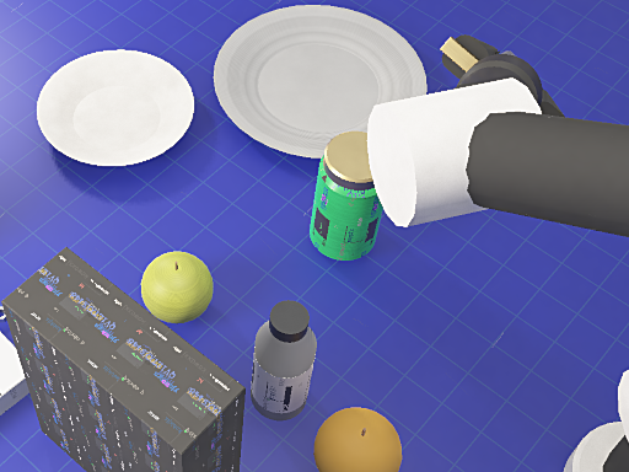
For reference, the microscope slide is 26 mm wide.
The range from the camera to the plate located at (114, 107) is 1032 mm.
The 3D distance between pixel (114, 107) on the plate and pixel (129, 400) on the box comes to 490 mm.
